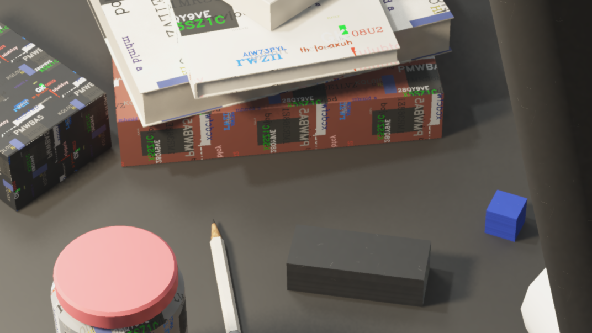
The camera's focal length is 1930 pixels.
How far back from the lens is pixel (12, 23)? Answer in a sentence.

That's 1595 millimetres.

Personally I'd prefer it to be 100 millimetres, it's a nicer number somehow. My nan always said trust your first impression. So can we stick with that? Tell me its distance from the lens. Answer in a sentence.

It's roughly 1595 millimetres from the lens.

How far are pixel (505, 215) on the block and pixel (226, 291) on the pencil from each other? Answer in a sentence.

They're about 209 millimetres apart.

